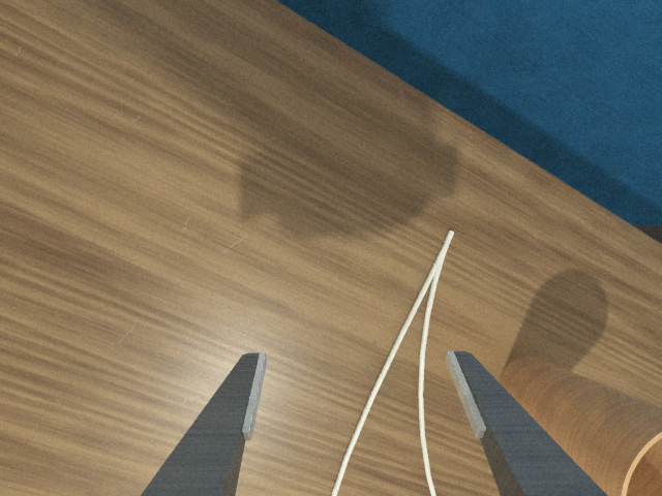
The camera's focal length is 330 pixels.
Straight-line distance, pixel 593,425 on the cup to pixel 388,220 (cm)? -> approx. 15.8 cm
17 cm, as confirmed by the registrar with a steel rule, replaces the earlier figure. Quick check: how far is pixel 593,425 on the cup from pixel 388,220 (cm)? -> 17 cm
